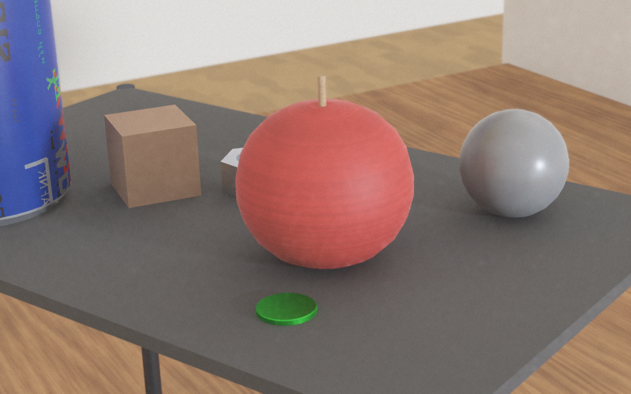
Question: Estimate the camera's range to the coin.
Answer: 38 cm.

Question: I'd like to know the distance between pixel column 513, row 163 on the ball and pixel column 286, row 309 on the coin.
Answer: 10.2 cm.

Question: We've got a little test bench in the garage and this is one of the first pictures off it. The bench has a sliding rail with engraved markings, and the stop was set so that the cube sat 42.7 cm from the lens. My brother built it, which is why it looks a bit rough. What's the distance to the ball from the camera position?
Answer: 39 cm.

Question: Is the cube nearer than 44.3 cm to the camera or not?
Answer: Yes.

